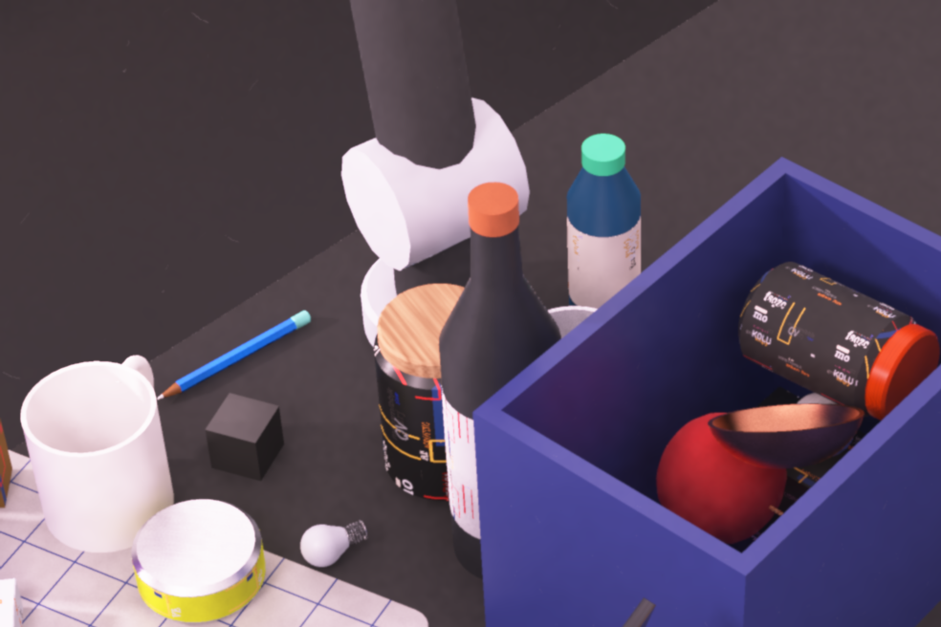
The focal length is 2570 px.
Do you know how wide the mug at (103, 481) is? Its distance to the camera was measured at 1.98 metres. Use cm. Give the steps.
Depth = 198.0 cm (given)
Opposite edges: (32, 468), (163, 446)
Size in pixels = √((163 − 32)² + (468 − 446)²) = 133 px
Actual size = depth × size in pixels ÷ focal length = 198.0 × 133 ÷ 2570 = 10.2 cm
